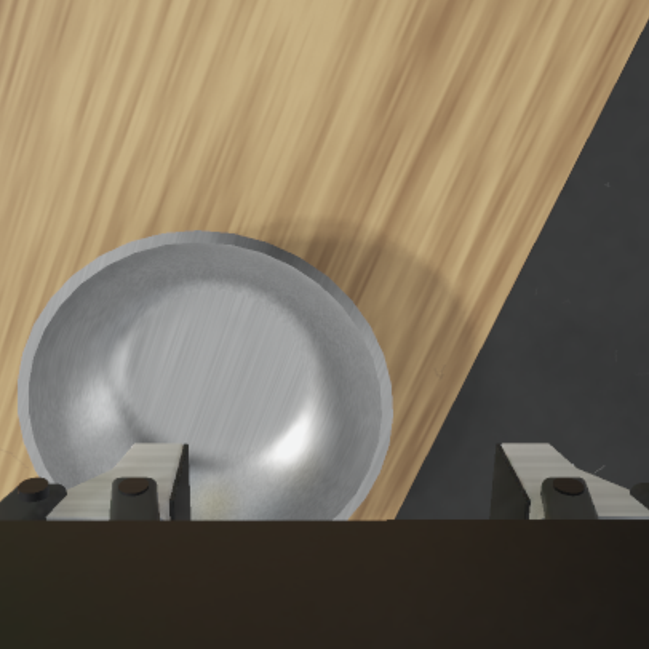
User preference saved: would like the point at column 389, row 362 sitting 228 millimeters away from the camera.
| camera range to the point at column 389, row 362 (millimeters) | 238 |
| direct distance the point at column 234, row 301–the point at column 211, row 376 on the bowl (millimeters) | 25 |
